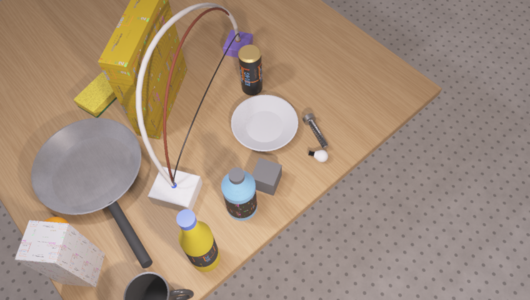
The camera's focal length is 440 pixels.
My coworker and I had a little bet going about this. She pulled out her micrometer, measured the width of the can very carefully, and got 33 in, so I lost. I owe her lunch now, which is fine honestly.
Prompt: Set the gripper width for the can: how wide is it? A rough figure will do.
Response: I think there's been a mix-up: it looks like 2 in, not 33 in.

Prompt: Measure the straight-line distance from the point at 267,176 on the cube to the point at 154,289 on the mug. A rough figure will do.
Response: 13 in

